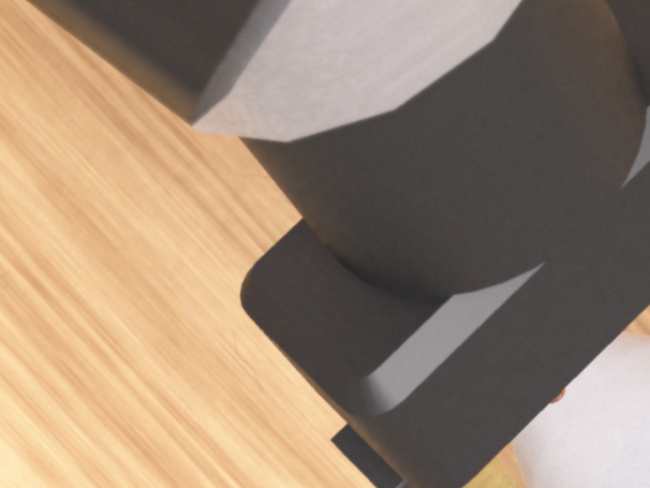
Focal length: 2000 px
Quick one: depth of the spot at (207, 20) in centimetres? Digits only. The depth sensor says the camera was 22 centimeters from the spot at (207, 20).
22
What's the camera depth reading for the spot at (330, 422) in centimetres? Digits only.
61.7
